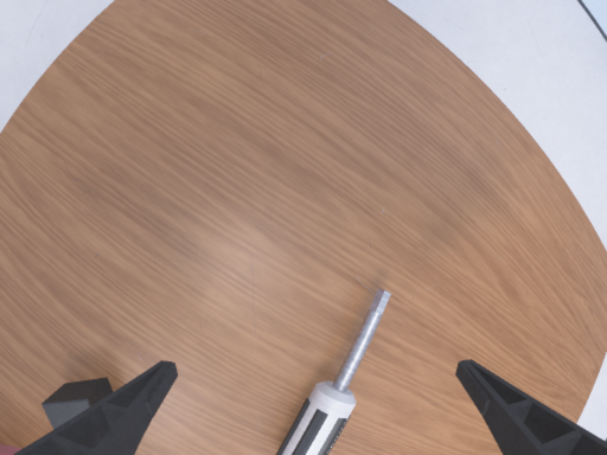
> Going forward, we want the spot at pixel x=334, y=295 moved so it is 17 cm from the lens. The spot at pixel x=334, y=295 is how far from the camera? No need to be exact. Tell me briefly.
Looks like 14 cm.
